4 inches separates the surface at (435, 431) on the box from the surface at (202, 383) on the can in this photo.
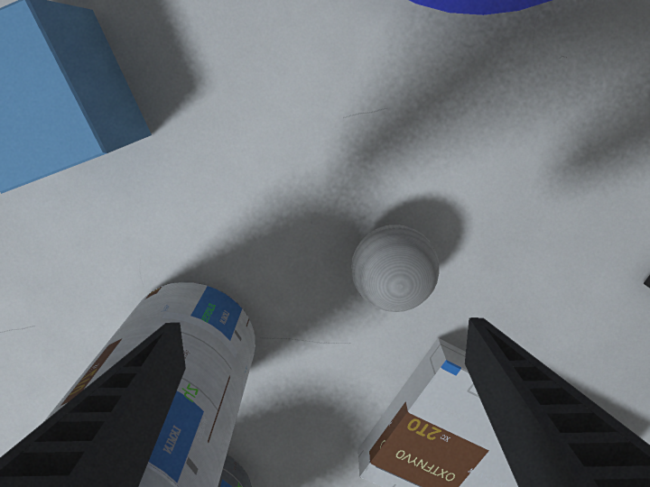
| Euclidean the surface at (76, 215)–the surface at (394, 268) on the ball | 5 inches. |
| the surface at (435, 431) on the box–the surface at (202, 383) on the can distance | 4 inches. |
